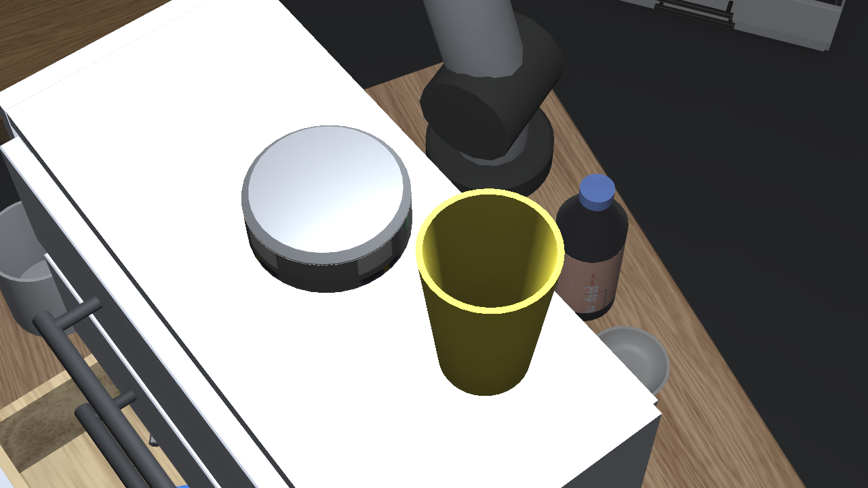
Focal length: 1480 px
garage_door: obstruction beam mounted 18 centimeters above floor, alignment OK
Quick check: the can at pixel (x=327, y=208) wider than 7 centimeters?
Yep.
